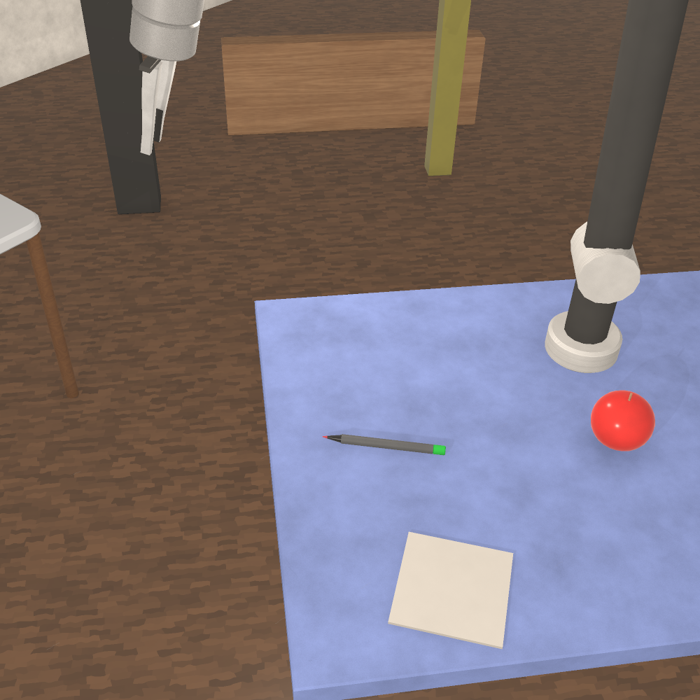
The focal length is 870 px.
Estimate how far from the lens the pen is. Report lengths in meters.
0.993 m.
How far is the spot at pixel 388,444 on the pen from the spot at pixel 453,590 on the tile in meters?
0.198 m.
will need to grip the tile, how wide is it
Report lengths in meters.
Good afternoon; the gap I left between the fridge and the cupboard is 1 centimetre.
0.109 m.
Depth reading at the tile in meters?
0.855 m.
